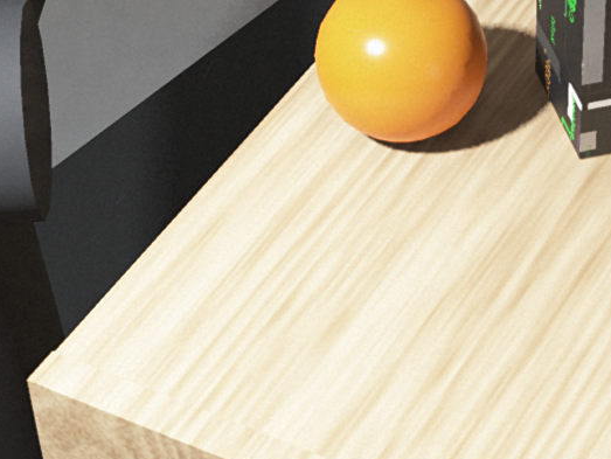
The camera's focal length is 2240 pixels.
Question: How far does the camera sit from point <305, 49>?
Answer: 174.3 centimetres

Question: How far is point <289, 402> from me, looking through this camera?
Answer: 80.7 centimetres

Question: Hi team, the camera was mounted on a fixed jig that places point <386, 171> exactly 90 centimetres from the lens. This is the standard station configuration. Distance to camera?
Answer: 90 centimetres

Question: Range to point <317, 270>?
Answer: 85.9 centimetres

